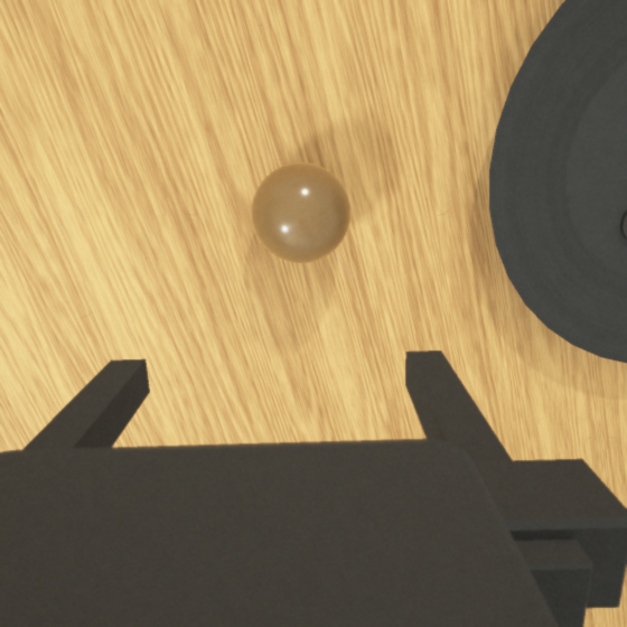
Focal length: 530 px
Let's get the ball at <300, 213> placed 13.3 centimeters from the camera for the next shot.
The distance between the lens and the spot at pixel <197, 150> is 31.6 centimeters.
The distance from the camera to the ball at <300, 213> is 27.4 centimeters.
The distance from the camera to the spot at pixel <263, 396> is 37.1 centimeters.
